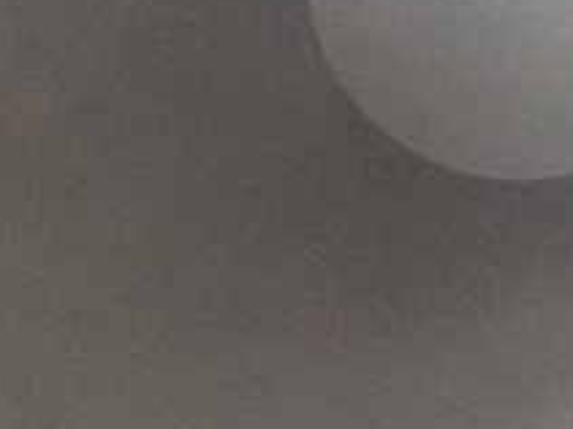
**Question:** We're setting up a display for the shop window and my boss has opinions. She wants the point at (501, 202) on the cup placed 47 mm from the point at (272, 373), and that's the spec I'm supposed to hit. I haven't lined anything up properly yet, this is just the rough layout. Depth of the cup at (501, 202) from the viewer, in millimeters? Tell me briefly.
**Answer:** Roughly 116 mm from the viewpoint.

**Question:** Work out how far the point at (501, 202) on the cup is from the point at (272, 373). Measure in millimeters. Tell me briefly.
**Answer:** approx 58 mm

